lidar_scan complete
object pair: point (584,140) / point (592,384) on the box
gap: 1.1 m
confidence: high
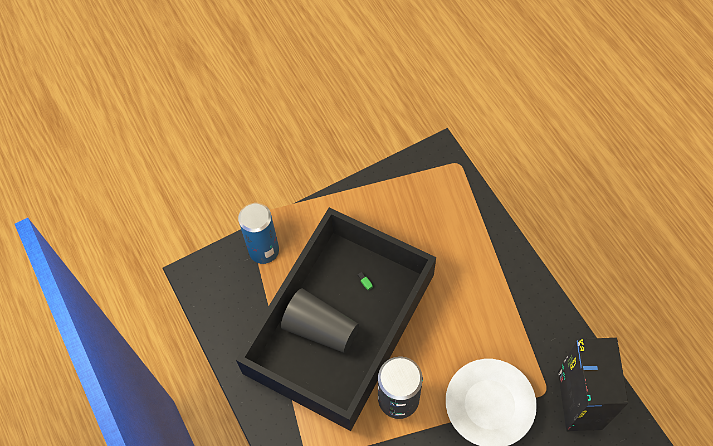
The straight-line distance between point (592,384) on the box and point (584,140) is 1.1 m.
